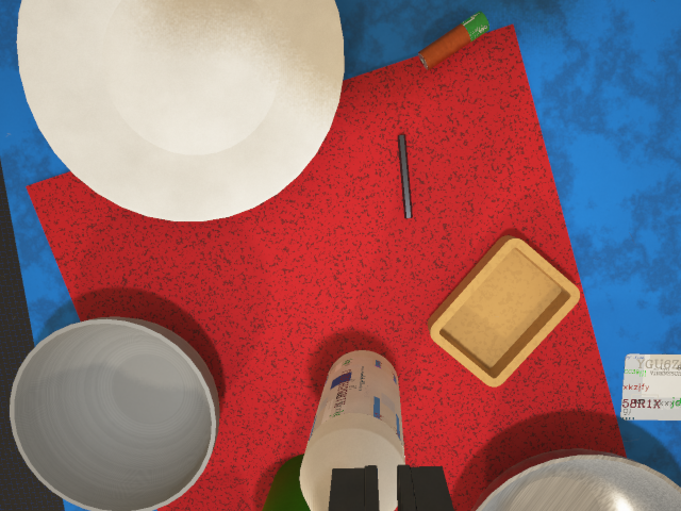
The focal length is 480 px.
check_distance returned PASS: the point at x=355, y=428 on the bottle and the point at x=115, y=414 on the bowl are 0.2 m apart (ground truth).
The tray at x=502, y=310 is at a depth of 0.303 m.
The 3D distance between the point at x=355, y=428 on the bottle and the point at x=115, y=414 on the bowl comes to 0.2 m.
